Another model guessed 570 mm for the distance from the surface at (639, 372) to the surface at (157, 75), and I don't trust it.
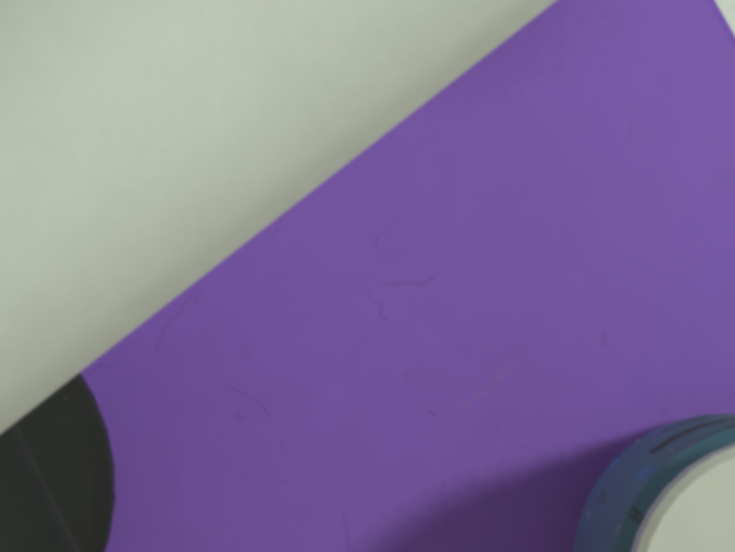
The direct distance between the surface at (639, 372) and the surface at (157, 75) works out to 534 mm.
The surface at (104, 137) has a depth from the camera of 419 mm.
